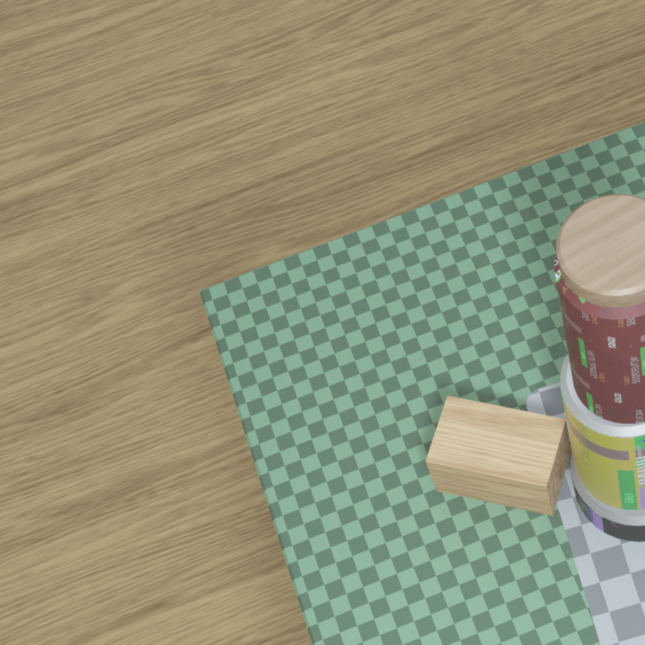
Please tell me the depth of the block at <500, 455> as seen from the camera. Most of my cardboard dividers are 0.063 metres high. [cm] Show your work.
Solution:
Physical span ≈ 8.6 cm
Edge pixels: (433, 440), (565, 468)
Span in pixels = sqrt((565 - 433)^2 + (468 - 440)^2) = 135 px
Focal length ≈ 1510 px
Distance = focal length * physical span / span in pixels = 1510 * 8.6 / 135 = 96.2 cm
